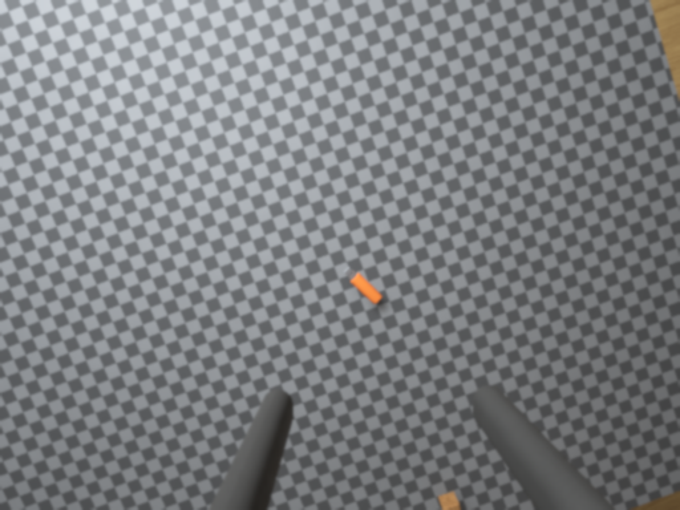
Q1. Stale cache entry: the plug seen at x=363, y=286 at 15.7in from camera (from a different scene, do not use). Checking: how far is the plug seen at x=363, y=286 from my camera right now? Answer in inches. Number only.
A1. 14.2

